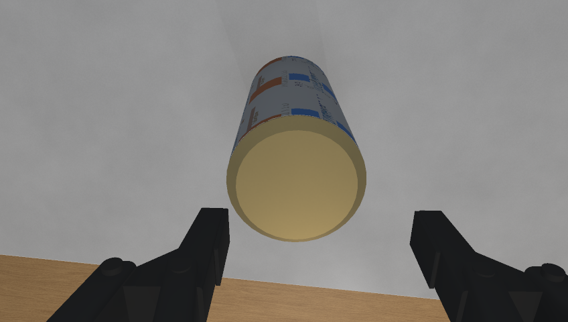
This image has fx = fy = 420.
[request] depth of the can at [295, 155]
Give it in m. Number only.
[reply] 0.15
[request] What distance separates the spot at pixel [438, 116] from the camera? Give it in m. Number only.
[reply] 0.284
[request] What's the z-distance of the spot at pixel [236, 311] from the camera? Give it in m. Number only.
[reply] 1.543
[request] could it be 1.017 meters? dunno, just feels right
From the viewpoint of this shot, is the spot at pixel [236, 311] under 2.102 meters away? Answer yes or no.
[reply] Yes.
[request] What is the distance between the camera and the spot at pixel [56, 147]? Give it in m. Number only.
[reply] 0.292
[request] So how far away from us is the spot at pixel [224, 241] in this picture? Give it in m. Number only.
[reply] 0.113
